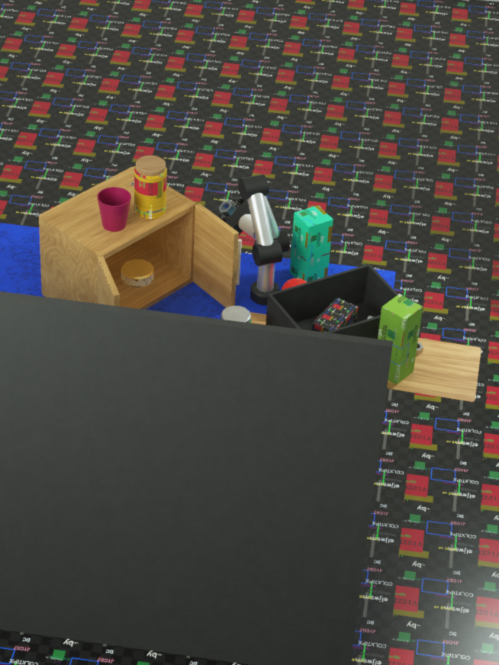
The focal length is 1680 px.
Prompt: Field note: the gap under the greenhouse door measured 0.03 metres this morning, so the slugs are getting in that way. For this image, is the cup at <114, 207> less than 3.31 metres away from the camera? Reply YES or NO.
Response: NO.

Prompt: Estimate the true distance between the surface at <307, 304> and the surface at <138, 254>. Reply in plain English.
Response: Approximately 0.51 metres.

